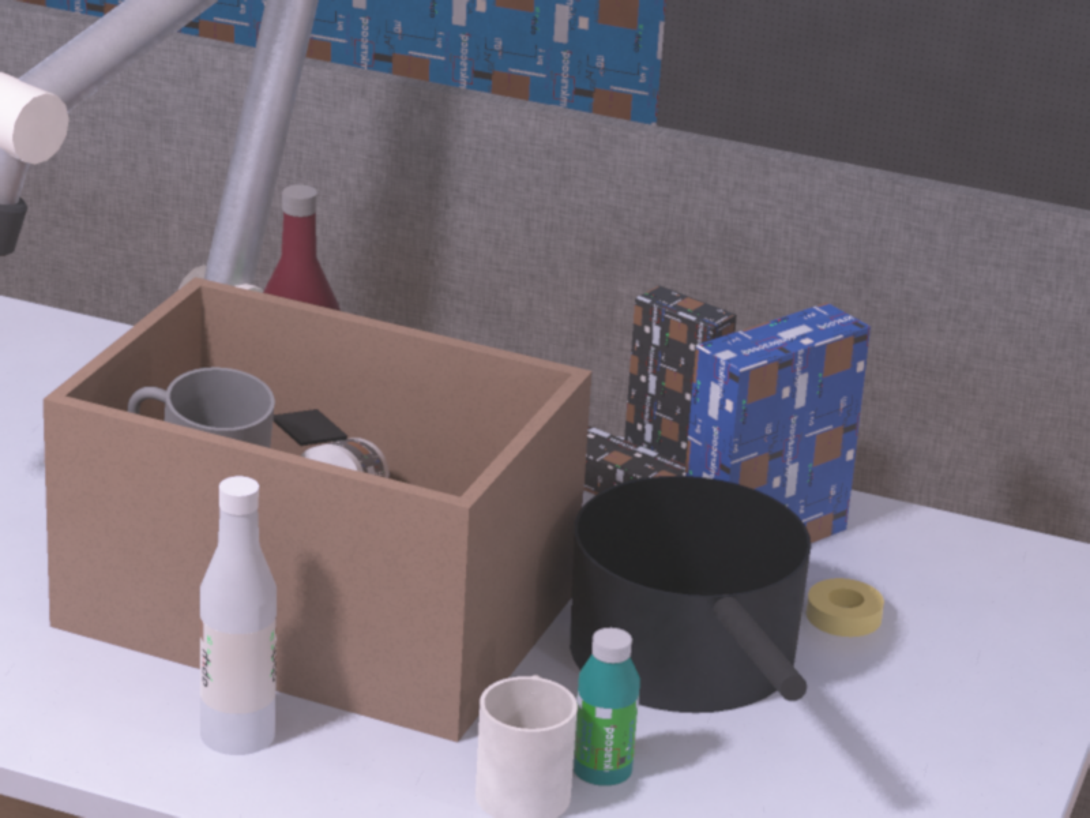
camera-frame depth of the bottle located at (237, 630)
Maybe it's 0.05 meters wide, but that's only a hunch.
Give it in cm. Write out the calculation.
Actual span ≈ 5.8 cm
Edges: (200, 616), (275, 616)
Span in pixels = 275 - 200 = 75 px
Focal length ≈ 2950 px
Distance = focal length * actual span / span in pixels = 2950 * 5.8 / 75 = 228.1 cm
